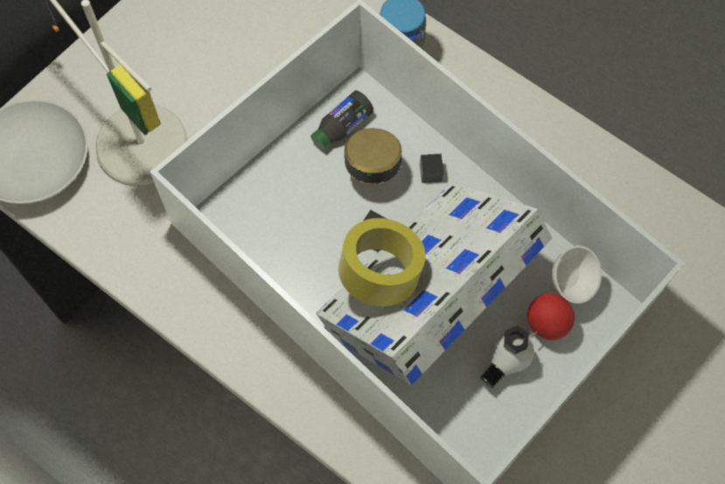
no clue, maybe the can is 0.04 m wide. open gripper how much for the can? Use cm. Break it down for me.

Distance from the camera ≈ 146.2 cm
Edge pixels: (345, 155), (401, 155)
Size in the image = 401 − 345 = 56 px
Focal length ≈ 1000 px
Actual size = distance from the camera × size in the image / focal length = 146.2 × 56 / 1000 = 8.2 cm
